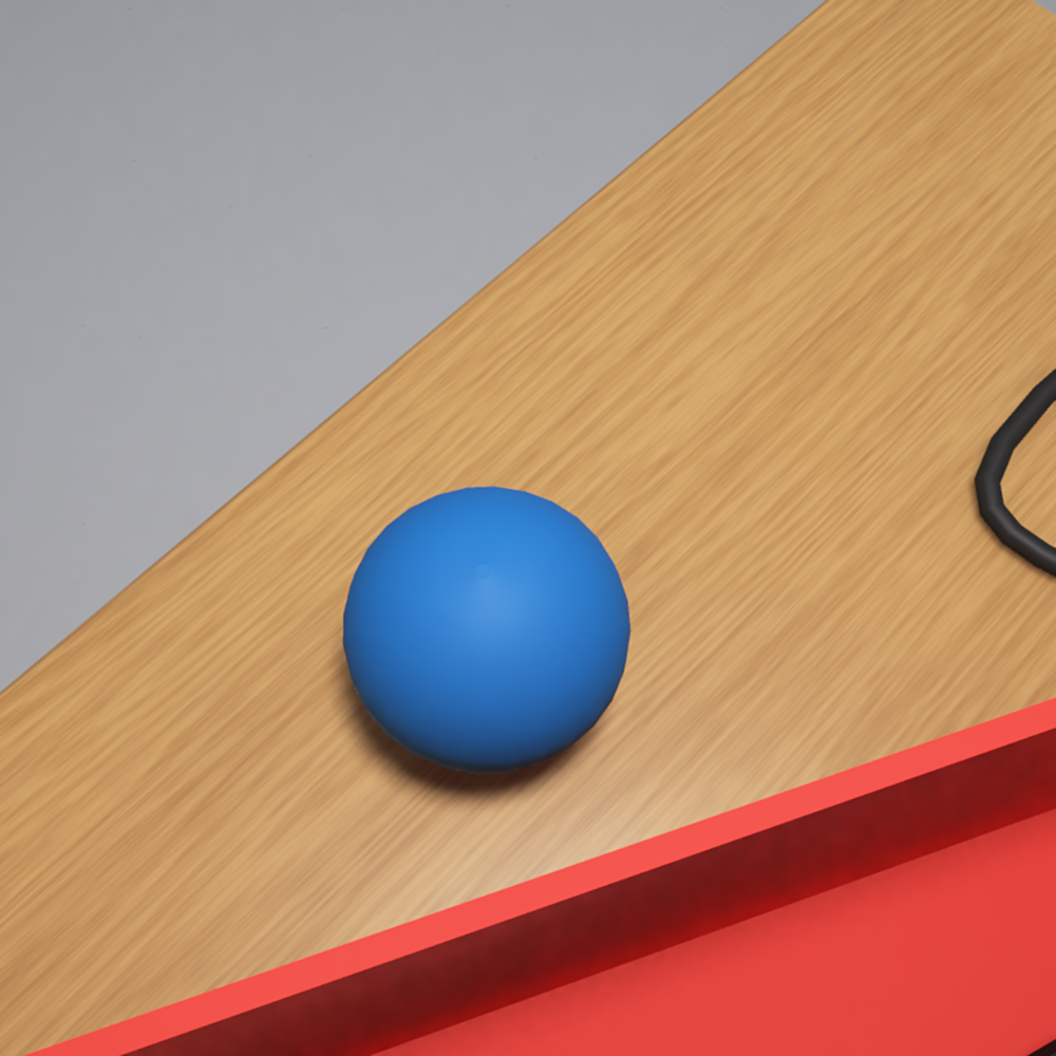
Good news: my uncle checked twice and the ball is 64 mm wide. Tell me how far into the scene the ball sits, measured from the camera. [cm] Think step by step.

Actual size = 6.4 cm (your figure)
Opposite edges: (358, 693), (614, 565)
Size in the image = sqrt((614 - 358)**2 + (693 - 565)**2) = 286 px
Focal length ~ 1360 px
Depth = focal length * actual size / size in the image = 1360 * 6.4 / 286 = 30.4 cm
